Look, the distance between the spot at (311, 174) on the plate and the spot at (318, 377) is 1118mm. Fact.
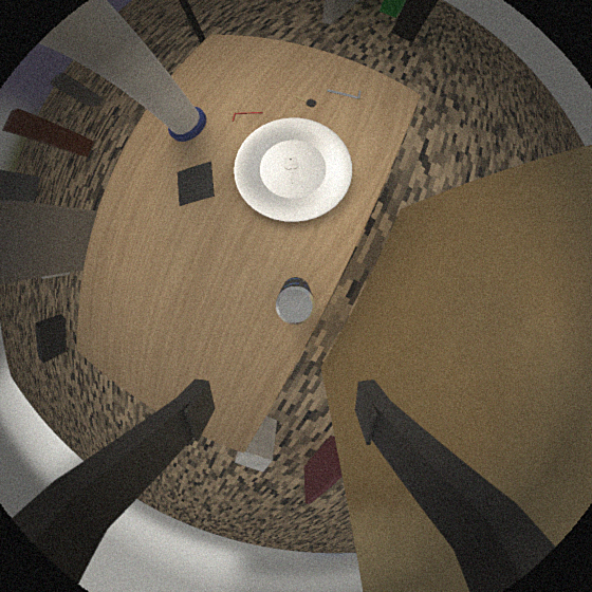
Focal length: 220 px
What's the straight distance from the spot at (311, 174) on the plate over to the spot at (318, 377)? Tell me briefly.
It comes to 1118mm.
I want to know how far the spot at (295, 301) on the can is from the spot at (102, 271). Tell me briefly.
It comes to 464mm.
